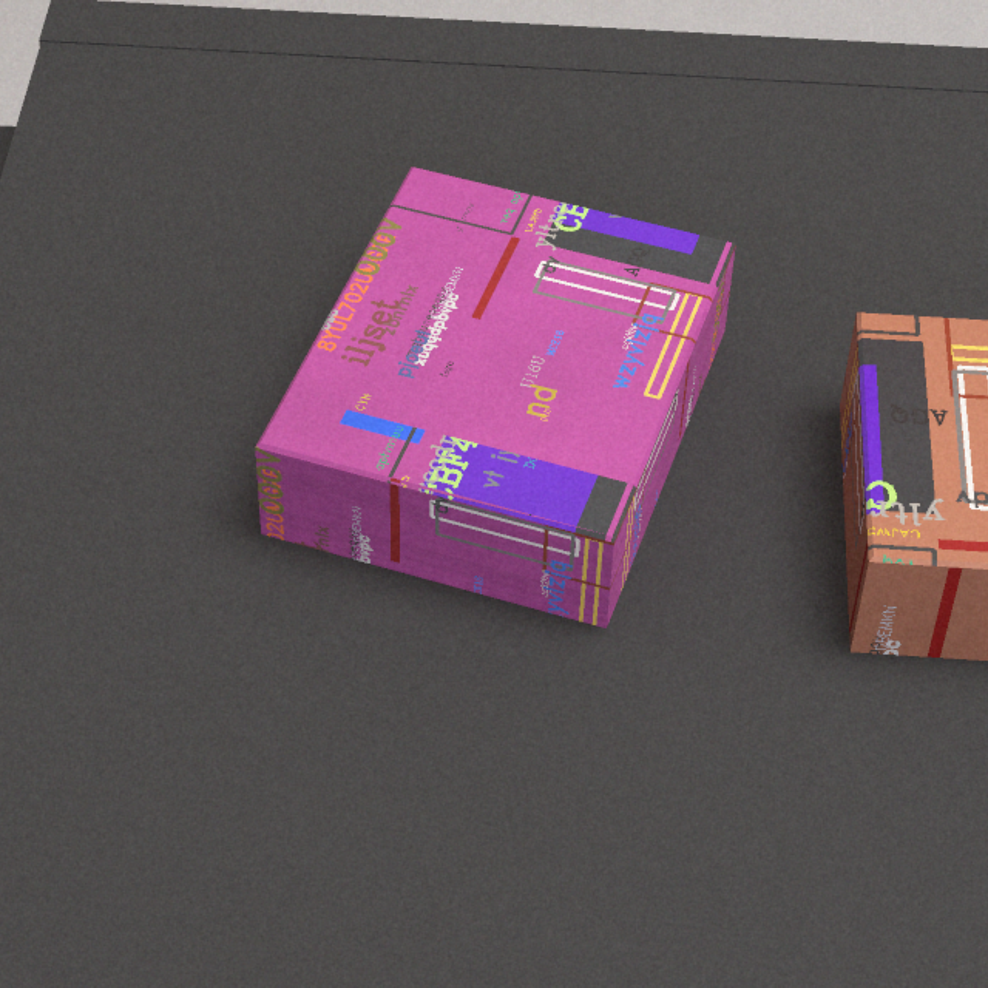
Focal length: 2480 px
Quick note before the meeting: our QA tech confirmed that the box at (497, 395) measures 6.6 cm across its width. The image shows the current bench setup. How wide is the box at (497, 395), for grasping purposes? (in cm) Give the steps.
Real span = 6.6 cm (given)
There's nothing to calculate: the width is 6.6 cm.
